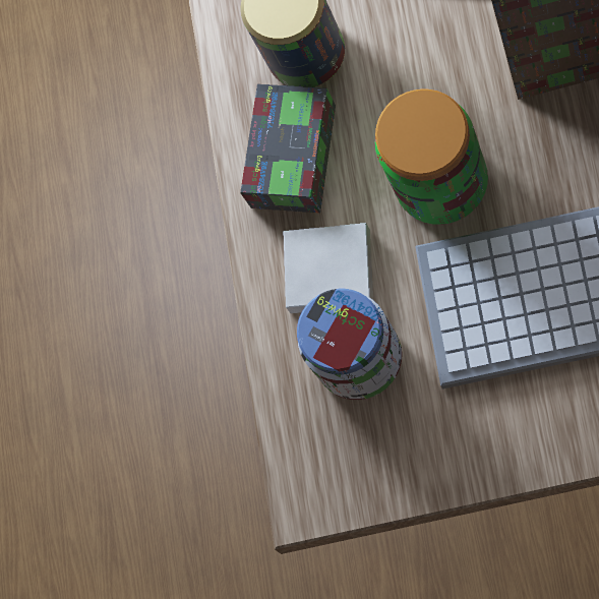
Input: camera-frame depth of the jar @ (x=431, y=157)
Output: 1.63 meters
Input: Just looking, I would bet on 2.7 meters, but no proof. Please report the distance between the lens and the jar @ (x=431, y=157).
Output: 1.63 meters
